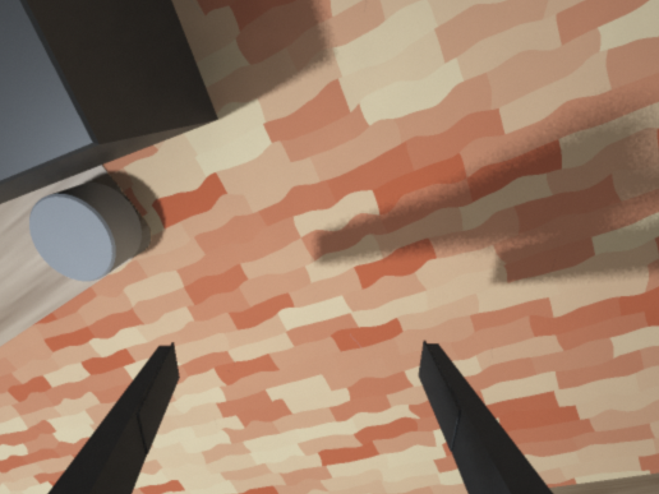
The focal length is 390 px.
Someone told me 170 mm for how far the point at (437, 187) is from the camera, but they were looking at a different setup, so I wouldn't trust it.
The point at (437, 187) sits 154 mm from the camera.
